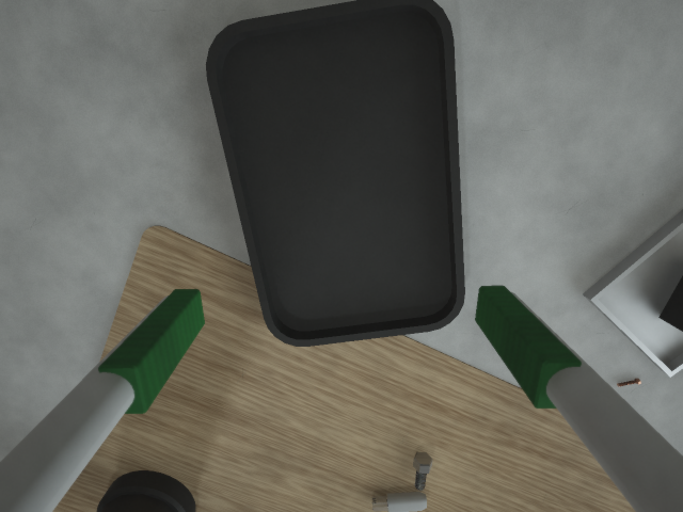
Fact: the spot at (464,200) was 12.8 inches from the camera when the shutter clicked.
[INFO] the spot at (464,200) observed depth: 12.8 inches
